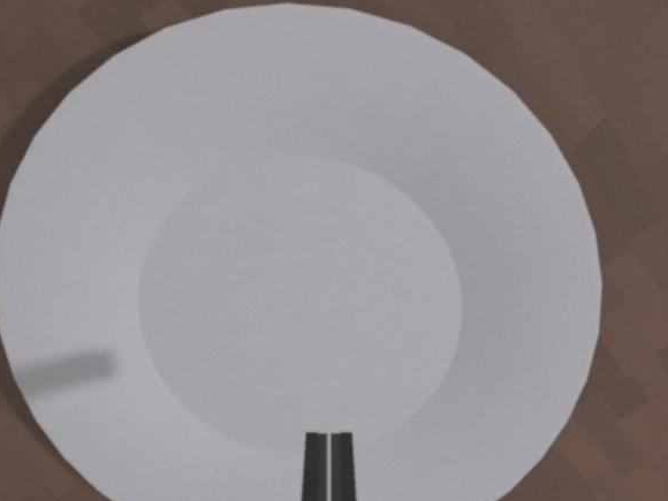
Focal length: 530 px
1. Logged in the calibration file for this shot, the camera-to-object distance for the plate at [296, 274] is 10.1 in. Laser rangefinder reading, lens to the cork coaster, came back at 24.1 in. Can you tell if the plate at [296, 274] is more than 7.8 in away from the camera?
Yes
